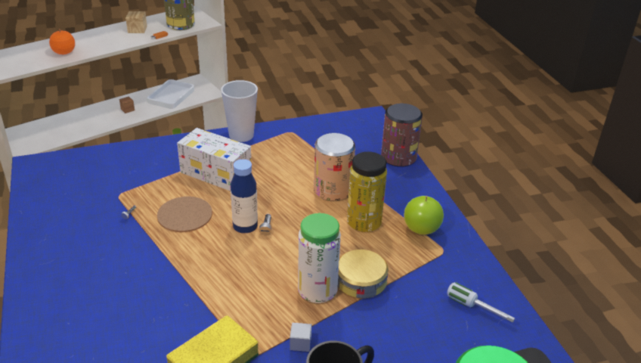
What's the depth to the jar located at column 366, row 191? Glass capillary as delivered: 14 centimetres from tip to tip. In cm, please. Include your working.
Physical size ~ 6.1 cm
Edge pixels: (348, 190), (384, 193)
Size in the image = sqrt((384 - 348)**2 + (193 - 190)**2) = 36 px
Focal length ~ 690 px
Distance from the camera = focal length * physical size / size in the image = 690 * 6.1 / 36 = 116.9 cm
